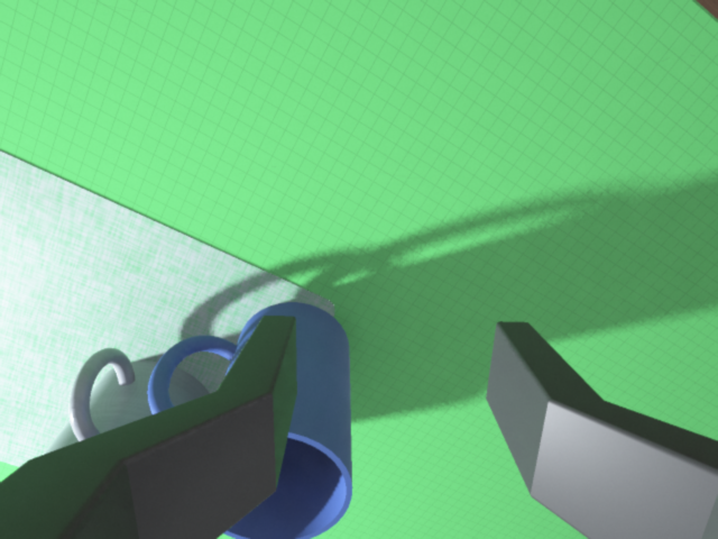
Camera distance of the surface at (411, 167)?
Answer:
10.5 inches
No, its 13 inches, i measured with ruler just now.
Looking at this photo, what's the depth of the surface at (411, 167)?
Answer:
13 inches
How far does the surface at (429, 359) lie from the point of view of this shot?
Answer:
15.9 inches
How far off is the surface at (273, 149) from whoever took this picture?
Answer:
12.7 inches
